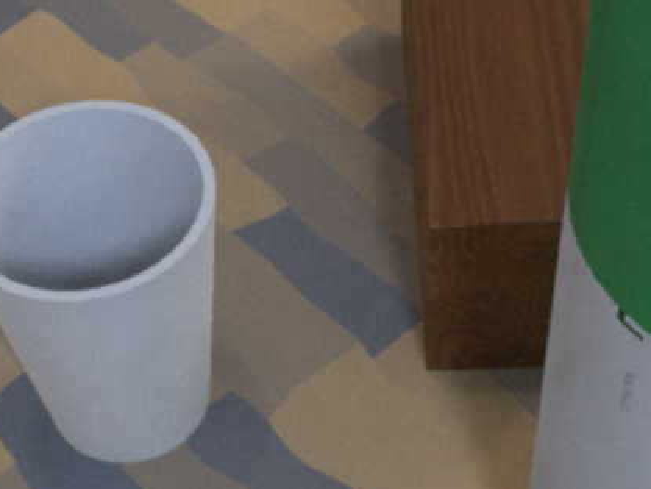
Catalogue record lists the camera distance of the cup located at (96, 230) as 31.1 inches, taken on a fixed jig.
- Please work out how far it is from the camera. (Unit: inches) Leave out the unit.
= 31.1
